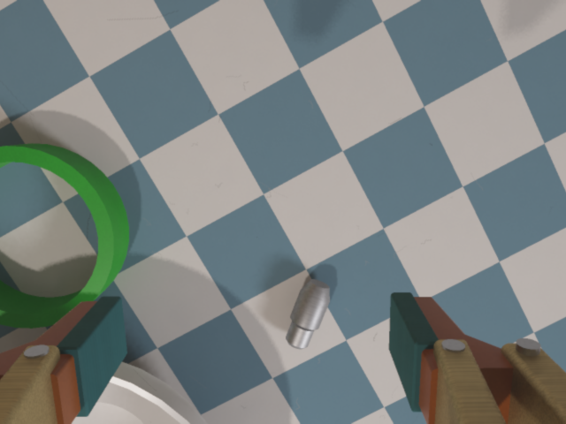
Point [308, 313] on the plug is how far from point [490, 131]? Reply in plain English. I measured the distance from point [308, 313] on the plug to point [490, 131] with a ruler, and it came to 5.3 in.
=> It comes to 5.3 in.
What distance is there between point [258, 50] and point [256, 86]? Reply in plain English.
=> Straight line: 0.7 in.
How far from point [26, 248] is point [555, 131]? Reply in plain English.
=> Straight line: 11.3 in.
